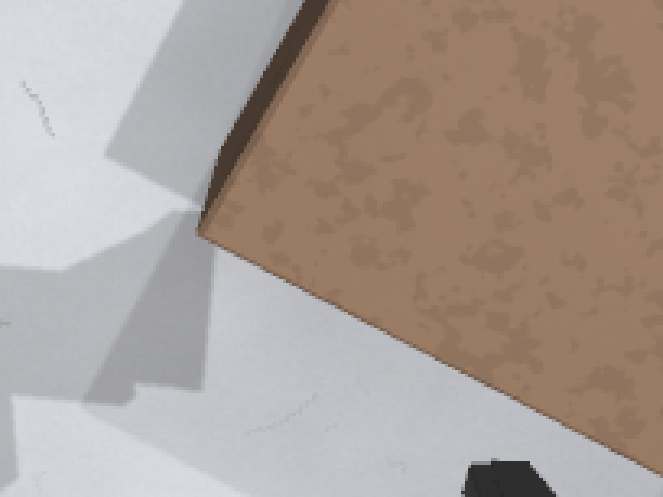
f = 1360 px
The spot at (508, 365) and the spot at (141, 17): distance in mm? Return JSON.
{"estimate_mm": 63}
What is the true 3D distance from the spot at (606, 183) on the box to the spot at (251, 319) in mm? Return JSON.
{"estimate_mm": 59}
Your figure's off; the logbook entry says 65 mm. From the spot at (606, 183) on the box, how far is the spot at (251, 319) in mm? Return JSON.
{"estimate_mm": 65}
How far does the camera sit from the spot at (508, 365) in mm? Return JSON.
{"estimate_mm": 175}
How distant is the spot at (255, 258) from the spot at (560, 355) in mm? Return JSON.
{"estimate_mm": 39}
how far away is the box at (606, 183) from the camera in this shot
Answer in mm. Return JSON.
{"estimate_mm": 165}
